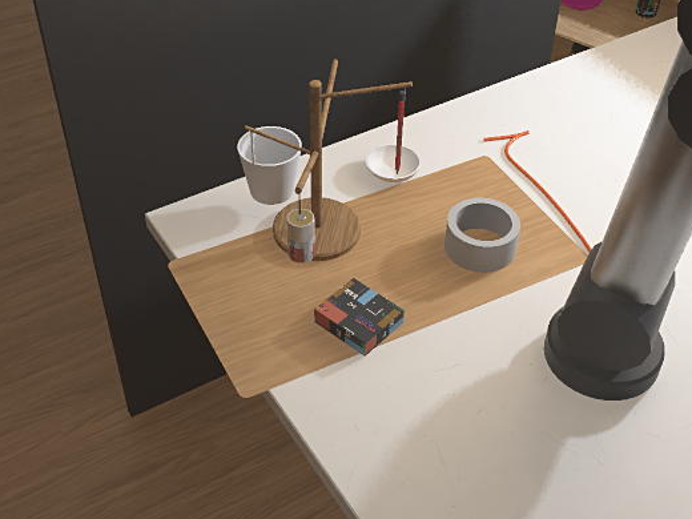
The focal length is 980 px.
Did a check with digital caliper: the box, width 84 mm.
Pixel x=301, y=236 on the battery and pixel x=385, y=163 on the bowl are 326 mm apart.
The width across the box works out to 84 mm.
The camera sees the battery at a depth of 1110 mm.
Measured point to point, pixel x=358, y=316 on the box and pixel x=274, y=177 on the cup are 218 mm apart.
